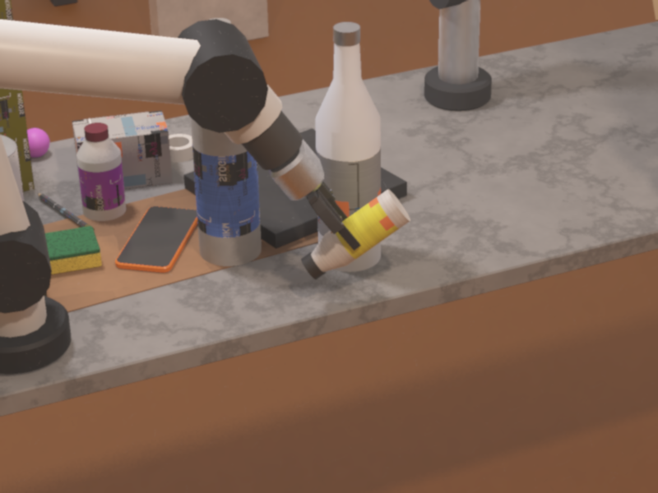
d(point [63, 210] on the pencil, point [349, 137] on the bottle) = 1.4 feet
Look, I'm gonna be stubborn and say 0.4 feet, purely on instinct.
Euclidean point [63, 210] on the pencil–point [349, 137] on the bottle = 1.4 feet
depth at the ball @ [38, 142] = 7.2 feet
